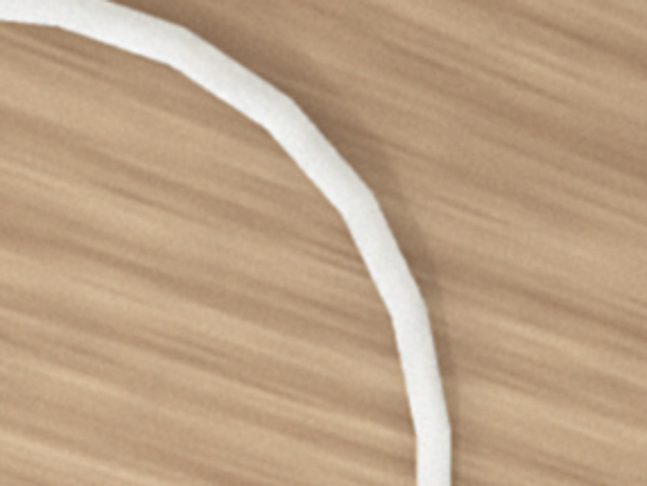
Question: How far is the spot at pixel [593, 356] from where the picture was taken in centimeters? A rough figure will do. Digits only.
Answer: 17

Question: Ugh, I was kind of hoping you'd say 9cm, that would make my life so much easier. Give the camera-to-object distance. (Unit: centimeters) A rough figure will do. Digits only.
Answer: 17

